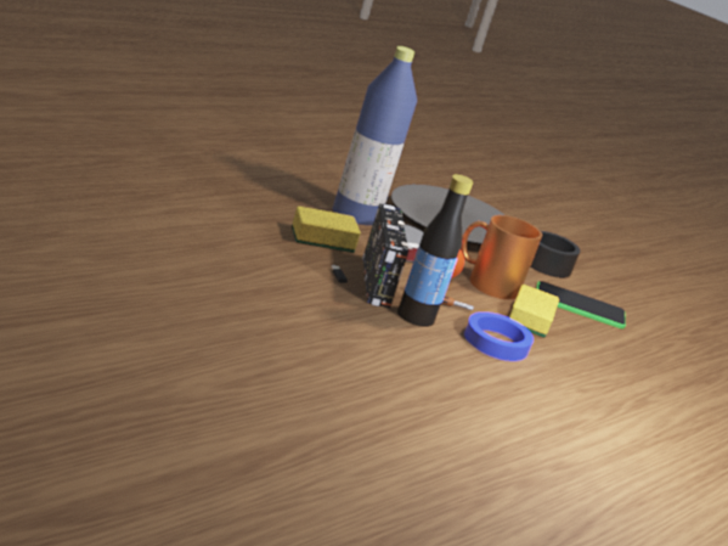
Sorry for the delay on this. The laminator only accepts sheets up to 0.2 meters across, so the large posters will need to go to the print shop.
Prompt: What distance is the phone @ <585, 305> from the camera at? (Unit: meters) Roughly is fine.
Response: 1.9

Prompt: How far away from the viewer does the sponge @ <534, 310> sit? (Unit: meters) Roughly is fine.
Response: 1.7

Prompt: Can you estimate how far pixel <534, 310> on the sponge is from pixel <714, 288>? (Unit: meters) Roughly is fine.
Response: 0.6

